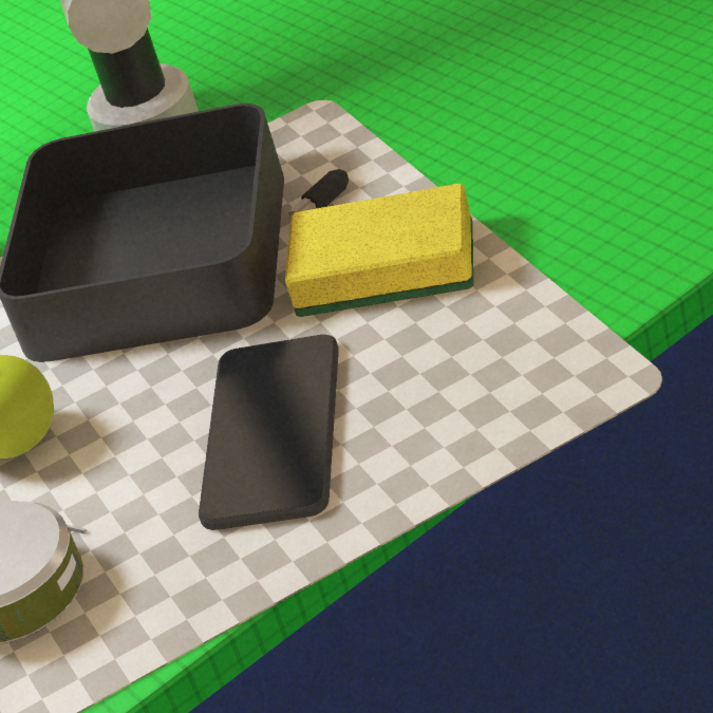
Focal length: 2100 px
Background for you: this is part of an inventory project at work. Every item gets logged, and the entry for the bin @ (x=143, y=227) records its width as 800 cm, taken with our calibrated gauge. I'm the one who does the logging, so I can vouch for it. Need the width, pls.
800 cm can't be right. It looks like about 18.6 cm.
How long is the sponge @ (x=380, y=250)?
11.6 cm
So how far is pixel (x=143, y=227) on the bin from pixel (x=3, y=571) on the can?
35.7 cm
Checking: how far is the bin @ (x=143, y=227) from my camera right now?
142.9 cm
